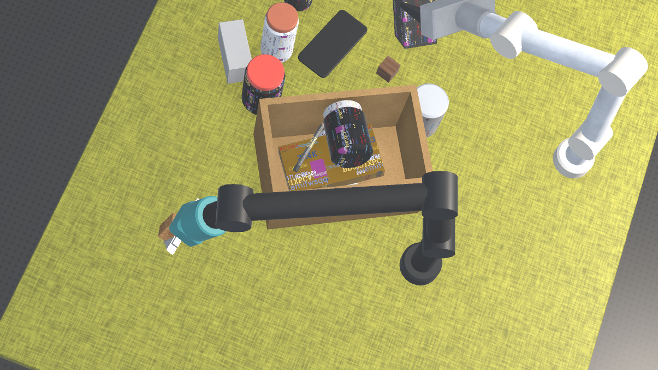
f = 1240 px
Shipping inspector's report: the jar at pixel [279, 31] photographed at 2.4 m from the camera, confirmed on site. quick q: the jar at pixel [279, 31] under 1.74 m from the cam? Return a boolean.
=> false
